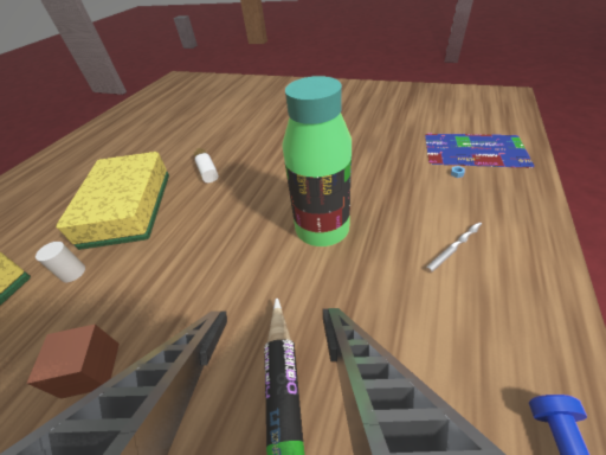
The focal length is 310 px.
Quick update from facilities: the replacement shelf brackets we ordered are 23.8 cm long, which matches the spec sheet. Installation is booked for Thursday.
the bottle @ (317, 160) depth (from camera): 17.1 cm.
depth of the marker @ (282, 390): 14.3 cm.
